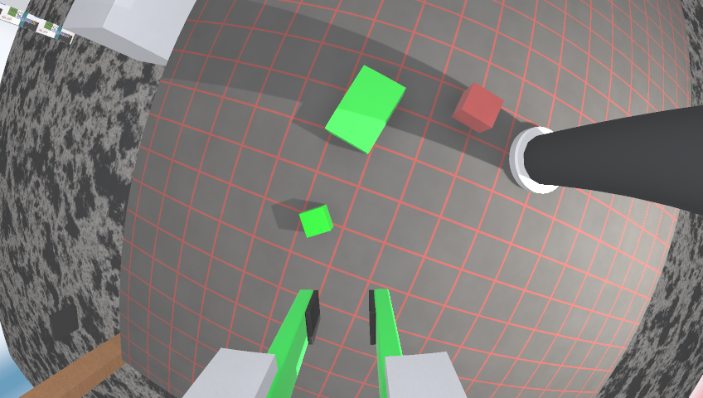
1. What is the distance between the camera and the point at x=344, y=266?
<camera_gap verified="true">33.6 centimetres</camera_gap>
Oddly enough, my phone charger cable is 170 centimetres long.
Depth: 33.6 centimetres.
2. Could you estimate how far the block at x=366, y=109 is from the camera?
29 centimetres from the camera.
